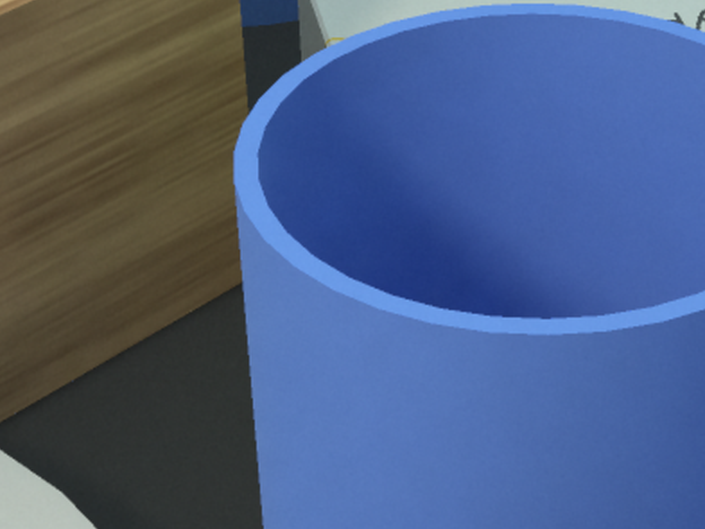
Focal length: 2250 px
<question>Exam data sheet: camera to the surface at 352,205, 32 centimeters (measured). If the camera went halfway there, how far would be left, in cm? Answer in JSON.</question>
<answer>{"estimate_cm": 16}</answer>
